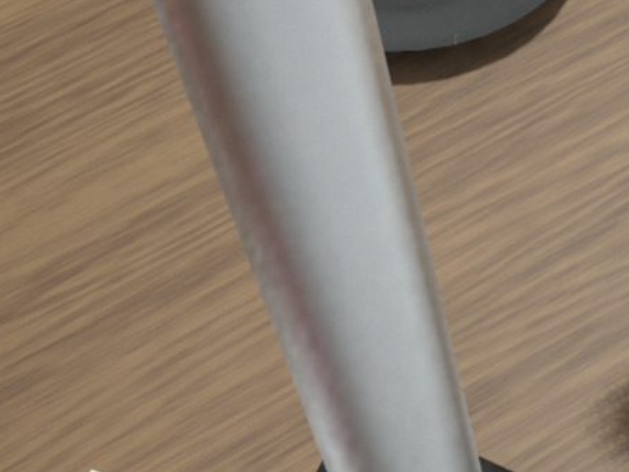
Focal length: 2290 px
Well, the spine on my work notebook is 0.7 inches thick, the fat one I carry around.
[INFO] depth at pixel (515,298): 37.9 inches
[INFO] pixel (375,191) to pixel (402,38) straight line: 21.2 inches
